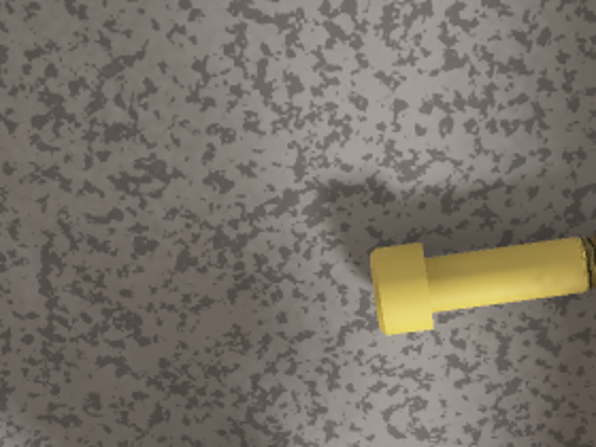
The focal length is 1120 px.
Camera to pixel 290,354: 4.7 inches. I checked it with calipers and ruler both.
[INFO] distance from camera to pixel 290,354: 4.7 inches
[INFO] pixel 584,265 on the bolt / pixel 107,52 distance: 1.9 inches
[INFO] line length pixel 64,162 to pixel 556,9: 1.9 inches
